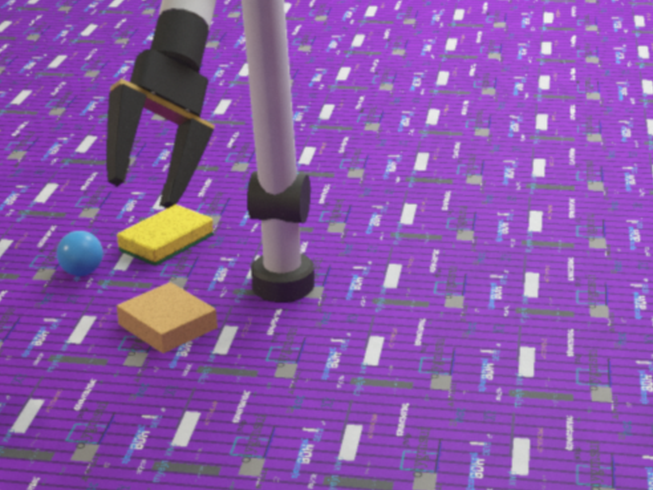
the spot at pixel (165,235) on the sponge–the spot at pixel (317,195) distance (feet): 0.8
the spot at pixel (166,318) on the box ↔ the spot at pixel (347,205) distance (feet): 1.3
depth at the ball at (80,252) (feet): 5.2
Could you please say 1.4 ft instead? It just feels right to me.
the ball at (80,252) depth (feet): 5.2
